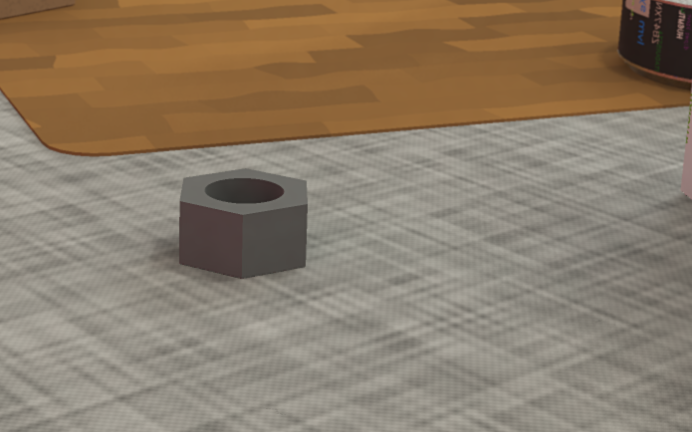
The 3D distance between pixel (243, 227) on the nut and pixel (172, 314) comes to 0.031 m.
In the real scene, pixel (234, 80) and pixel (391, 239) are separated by 0.162 m, point to point.
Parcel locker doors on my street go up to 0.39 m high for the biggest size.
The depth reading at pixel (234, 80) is 0.587 m.
